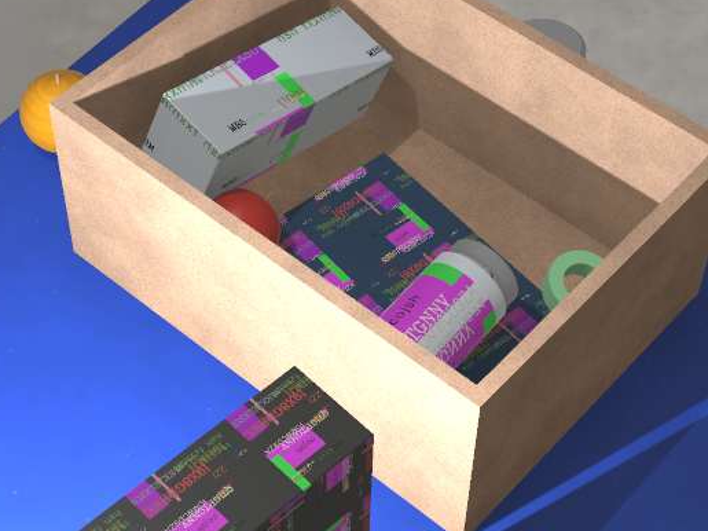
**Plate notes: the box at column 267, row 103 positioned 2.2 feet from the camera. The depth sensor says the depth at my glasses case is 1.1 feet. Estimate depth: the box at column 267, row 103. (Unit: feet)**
2.2

